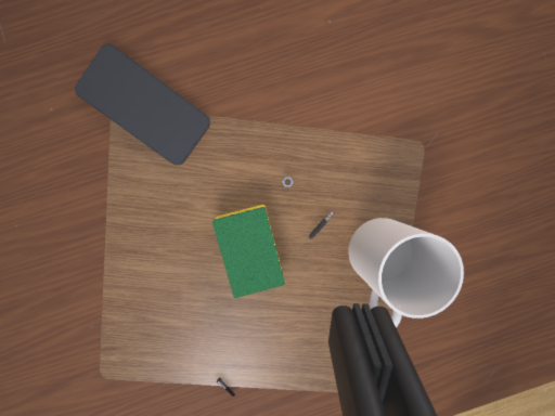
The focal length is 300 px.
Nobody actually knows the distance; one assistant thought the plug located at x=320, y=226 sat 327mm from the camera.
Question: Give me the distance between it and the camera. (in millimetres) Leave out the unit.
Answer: 406

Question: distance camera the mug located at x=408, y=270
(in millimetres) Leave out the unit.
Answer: 415

